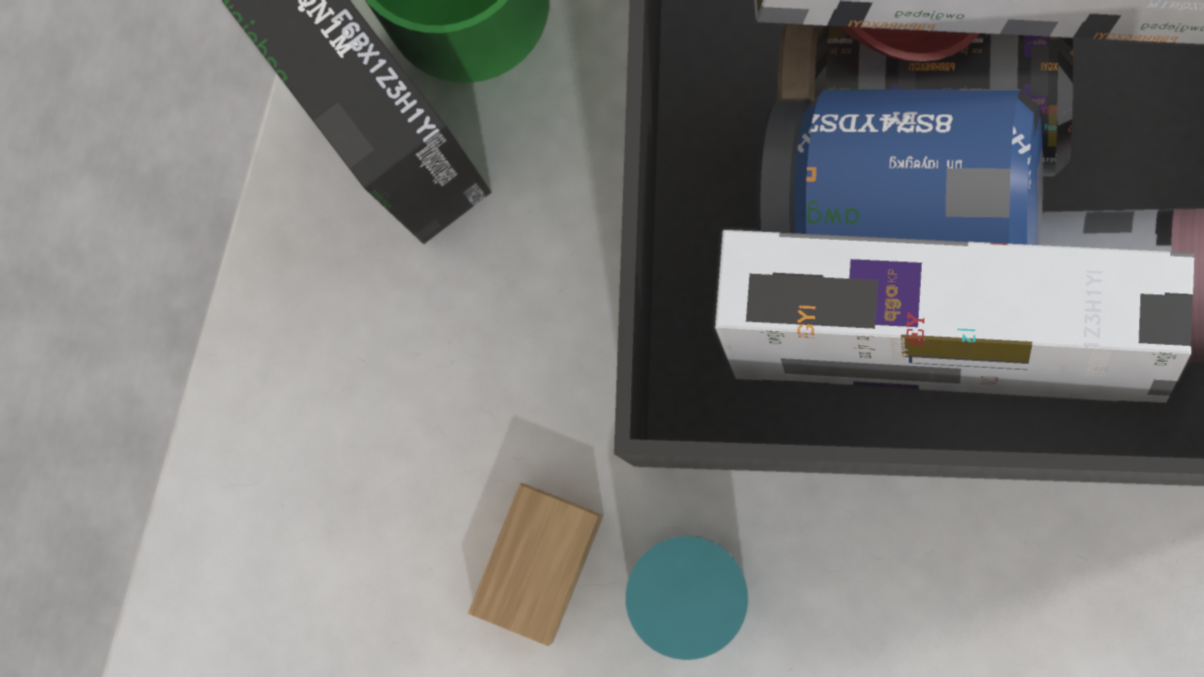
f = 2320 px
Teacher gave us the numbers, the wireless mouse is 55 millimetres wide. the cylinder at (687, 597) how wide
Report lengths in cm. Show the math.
Depth ≈ 97.3 cm
Edge pixels: (635, 630), (738, 565)
Apparent size = √((738 - 635)² + (630 - 565)²) = 122 px
Real size = depth · apparent size / focal length = 97.3 · 122 / 2320 = 5.1 cm
